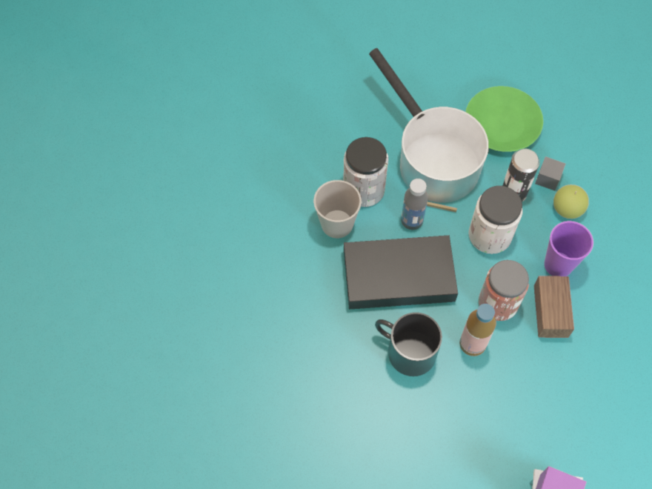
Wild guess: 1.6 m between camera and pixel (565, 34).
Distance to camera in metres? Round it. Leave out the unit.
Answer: 2
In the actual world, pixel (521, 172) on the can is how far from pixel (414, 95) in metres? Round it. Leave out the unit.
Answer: 0.3
